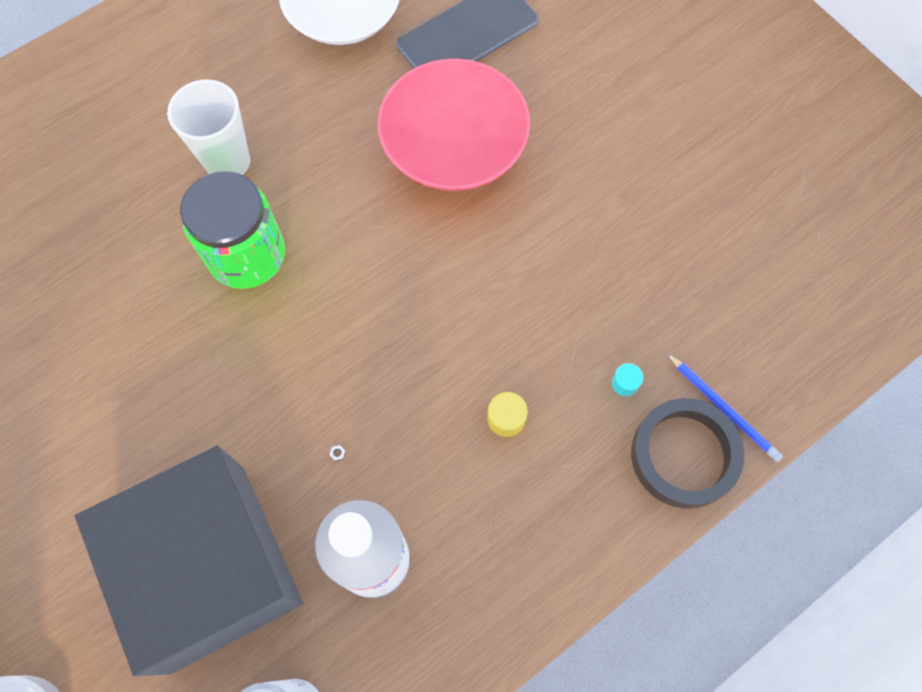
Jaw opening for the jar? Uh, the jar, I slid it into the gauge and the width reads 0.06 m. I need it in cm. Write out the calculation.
Real span = 6.0 cm (from the question)
There's nothing to calculate: the width is 6.0 cm.
